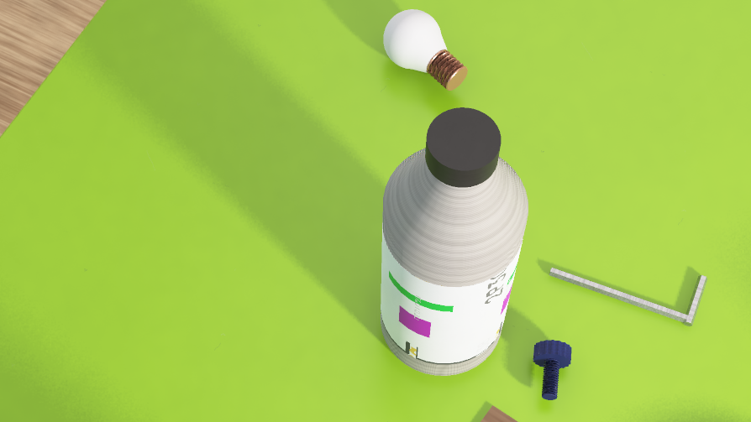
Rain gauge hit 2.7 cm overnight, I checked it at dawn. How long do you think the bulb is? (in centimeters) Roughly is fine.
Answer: That's around 5 cm.
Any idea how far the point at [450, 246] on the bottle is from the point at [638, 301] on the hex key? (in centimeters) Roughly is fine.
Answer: Roughly 17 cm in a straight line.
